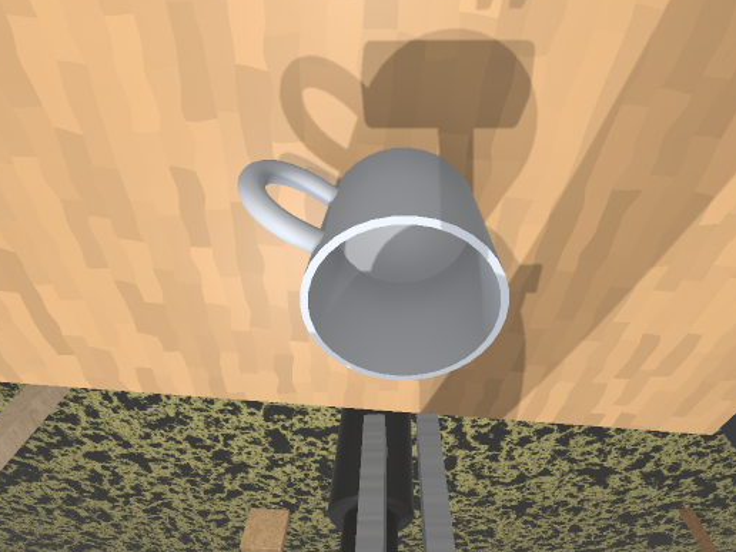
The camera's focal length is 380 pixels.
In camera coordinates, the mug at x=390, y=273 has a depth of 22.2 cm.
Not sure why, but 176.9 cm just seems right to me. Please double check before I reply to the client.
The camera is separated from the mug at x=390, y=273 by 22.2 cm.
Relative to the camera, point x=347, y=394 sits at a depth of 29.3 cm.
